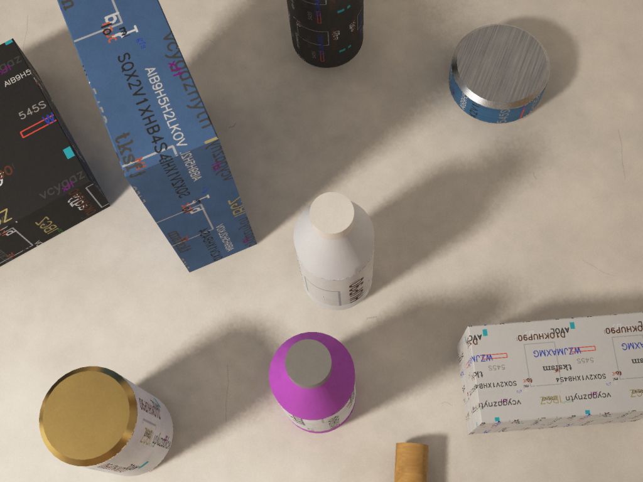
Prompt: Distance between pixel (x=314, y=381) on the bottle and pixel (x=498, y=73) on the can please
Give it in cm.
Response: approx. 34 centimetres

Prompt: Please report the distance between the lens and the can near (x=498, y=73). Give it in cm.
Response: approx. 72 centimetres

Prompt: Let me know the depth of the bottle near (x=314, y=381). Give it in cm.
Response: approx. 53 centimetres

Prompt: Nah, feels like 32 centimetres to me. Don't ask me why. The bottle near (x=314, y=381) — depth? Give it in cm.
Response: approx. 53 centimetres

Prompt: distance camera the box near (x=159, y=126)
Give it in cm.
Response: approx. 52 centimetres

